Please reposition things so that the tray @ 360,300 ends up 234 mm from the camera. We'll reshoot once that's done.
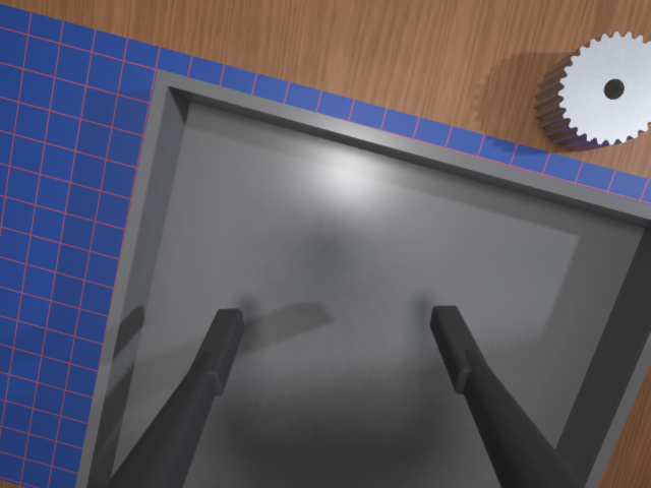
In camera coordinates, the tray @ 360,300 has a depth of 164 mm.
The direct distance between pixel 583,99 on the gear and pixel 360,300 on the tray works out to 132 mm.
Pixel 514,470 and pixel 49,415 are 233 mm apart.
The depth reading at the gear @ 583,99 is 135 mm.
